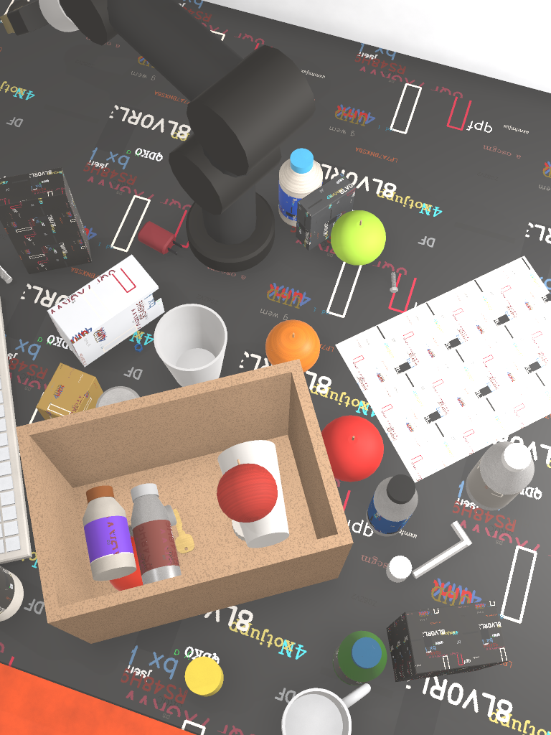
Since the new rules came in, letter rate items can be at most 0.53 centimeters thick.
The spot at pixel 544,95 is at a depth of 134.7 centimeters.
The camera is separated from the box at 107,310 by 112.6 centimeters.
